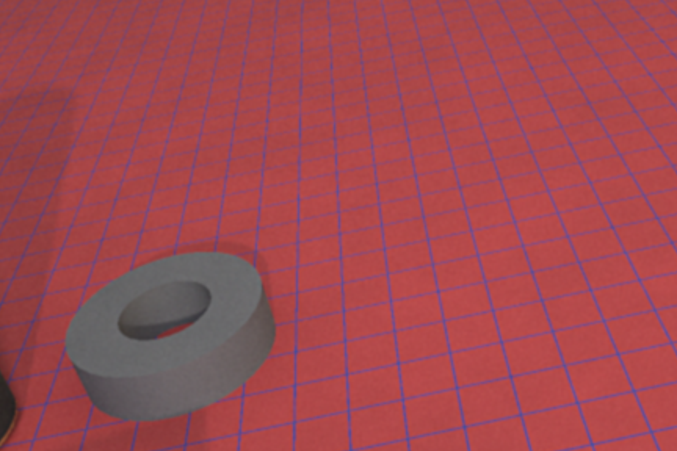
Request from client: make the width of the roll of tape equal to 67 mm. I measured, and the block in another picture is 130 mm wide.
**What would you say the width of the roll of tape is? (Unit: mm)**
~63 mm

